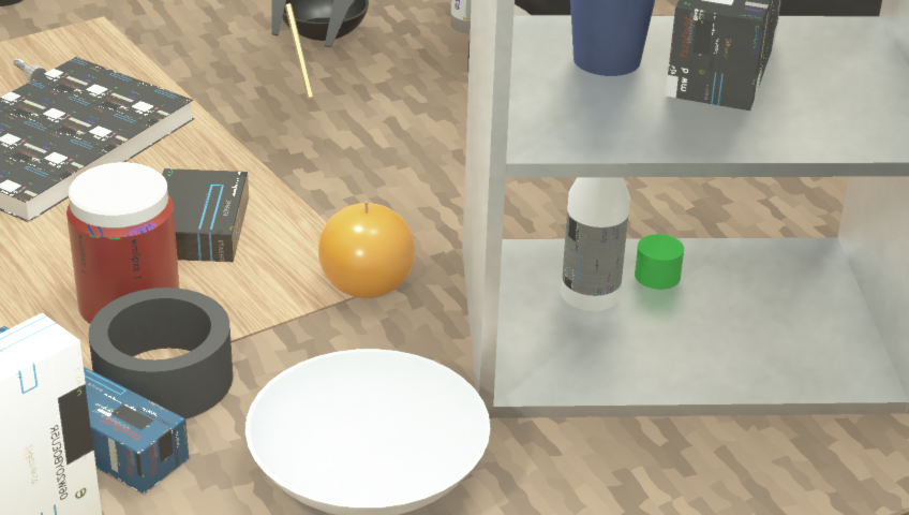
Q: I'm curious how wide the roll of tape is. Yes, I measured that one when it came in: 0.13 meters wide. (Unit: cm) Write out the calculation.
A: Physical size = 13.0 cm (given)
So the width is 13.0 cm.
